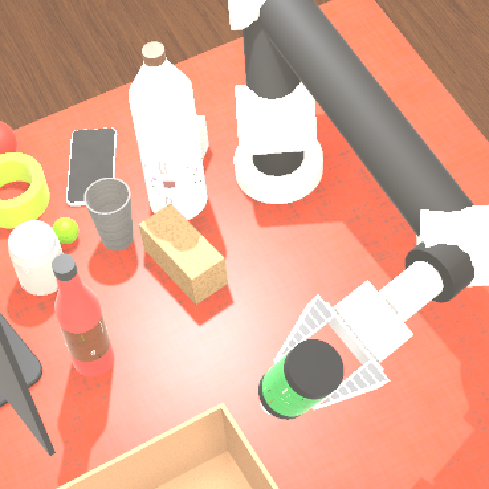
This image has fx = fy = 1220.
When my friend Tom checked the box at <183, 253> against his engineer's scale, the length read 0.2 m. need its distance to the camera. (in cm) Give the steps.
True size = 20.0 cm (from the question)
Opposite edges: (150, 218), (217, 289)
Apparent size = √((217 − 150)² + (289 − 218)²) = 98 px
Depth = focal length × true size ÷ apparent size = 1220 × 20.0 ÷ 98 = 249.0 cm
